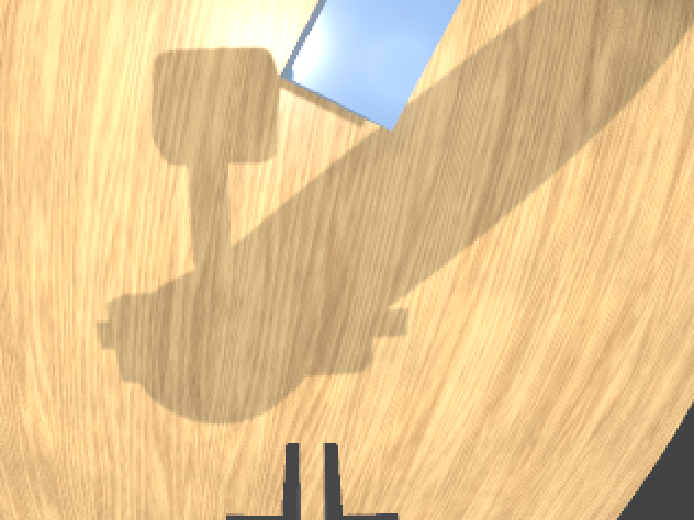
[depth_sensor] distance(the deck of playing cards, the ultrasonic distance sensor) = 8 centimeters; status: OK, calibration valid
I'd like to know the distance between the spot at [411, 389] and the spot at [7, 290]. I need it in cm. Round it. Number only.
22

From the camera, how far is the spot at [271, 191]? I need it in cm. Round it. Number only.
22

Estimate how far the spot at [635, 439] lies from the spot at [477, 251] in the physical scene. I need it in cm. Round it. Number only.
24

